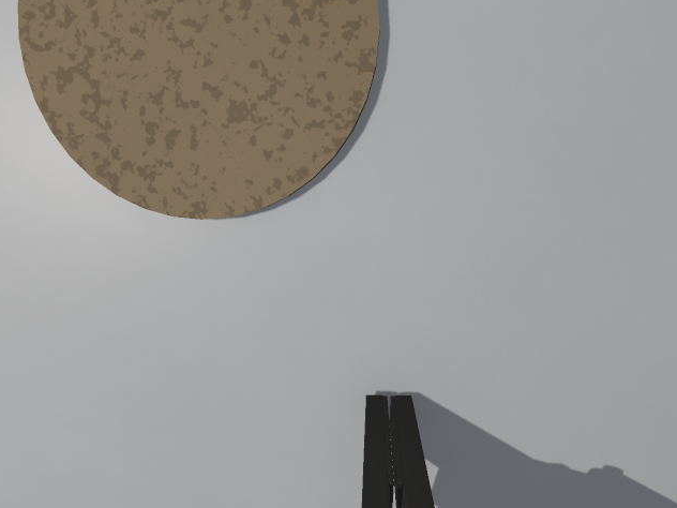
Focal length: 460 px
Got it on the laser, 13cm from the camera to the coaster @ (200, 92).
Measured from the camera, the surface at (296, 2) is 12cm away.
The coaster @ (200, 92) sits 13cm from the camera.
